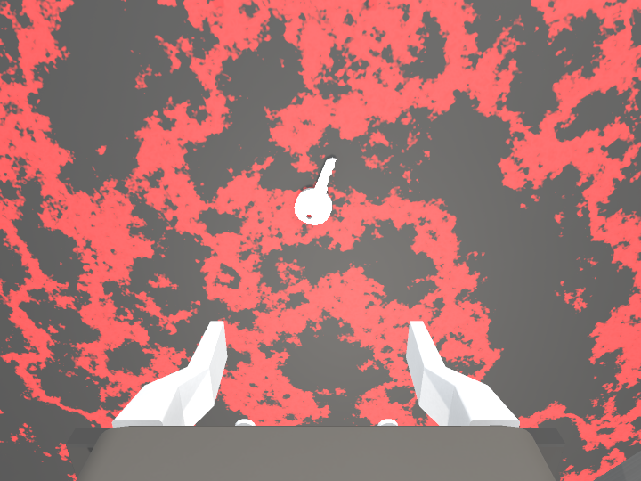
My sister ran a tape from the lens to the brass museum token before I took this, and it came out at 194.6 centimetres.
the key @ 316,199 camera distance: 30.5 centimetres
